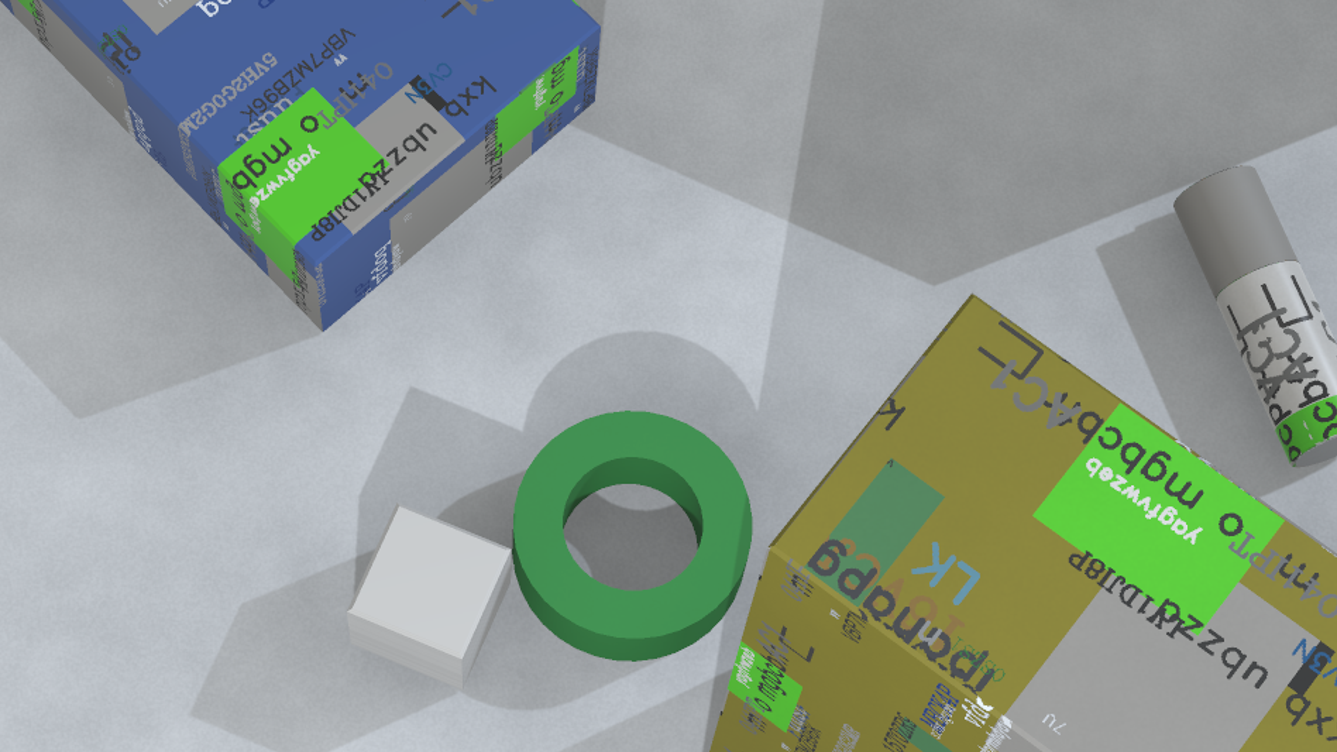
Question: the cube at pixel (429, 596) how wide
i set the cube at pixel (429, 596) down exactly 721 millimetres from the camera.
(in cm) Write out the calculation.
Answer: Depth = 72.1 cm (from the question)
Opposite edges: (366, 568), (491, 622)
Span in the image = √((491 − 366)² + (622 − 568)²) = 136 px
Focal length ≈ 3230 px
Physical span = depth × span in the image ÷ focal length = 72.1 × 136 ÷ 3230 = 3.0 cm
